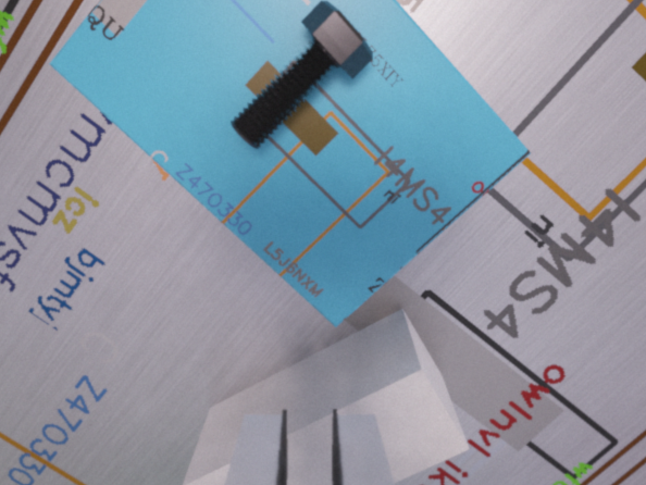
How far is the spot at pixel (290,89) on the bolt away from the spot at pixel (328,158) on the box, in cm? 2.3cm
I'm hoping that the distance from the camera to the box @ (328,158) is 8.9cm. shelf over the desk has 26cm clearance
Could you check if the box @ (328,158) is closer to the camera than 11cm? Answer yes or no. No
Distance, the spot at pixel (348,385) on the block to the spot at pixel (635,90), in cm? 12.5cm
